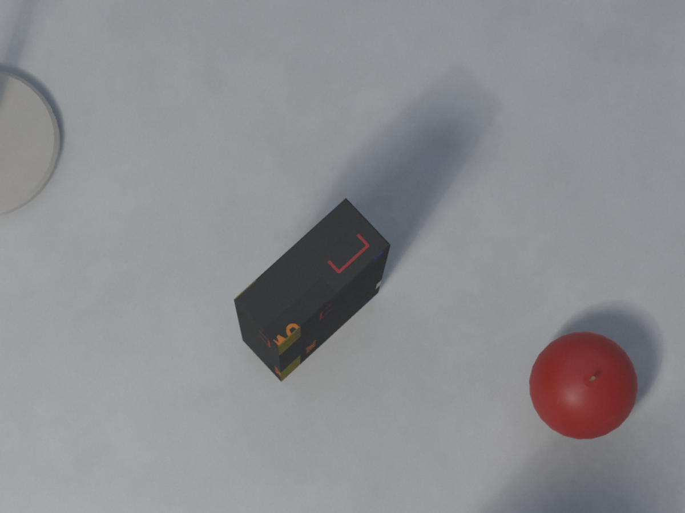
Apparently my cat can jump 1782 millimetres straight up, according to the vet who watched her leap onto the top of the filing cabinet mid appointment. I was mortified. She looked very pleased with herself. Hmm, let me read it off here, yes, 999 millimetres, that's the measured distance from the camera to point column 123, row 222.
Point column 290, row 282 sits 855 millimetres from the camera.
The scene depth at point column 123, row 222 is 999 millimetres.
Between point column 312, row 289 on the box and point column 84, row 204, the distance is 196 millimetres.
